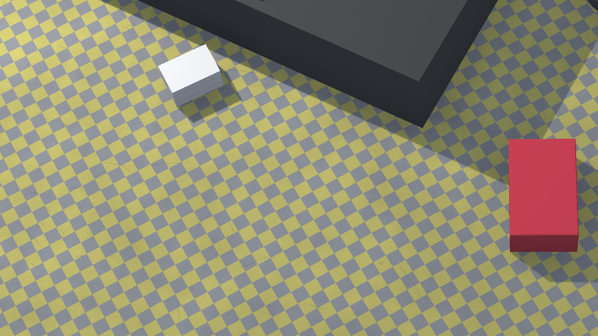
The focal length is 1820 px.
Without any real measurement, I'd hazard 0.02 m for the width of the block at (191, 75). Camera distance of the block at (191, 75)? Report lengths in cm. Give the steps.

Real span ≈ 4.3 cm
Endpoints: (166, 87), (215, 64)
Span in pixels = √((215 − 166)² + (87 − 64)²) = 54 px
Depth = focal length × real span / span in pixels = 1820 × 4.3 / 54 = 144.9 cm
